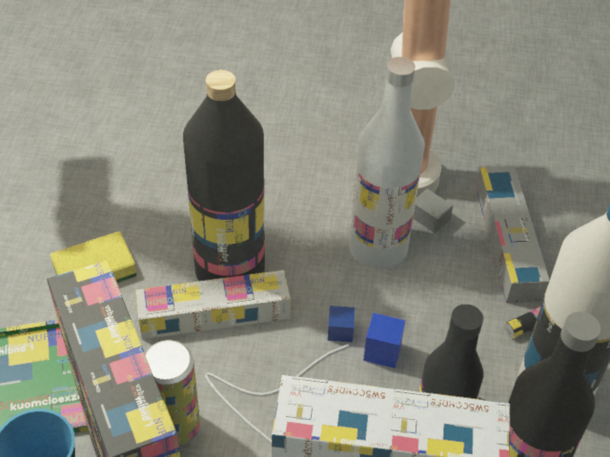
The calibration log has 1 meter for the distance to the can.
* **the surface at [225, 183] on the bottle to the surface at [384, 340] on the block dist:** 0.251 meters
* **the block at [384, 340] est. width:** 0.039 meters
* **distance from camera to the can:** 1 meter
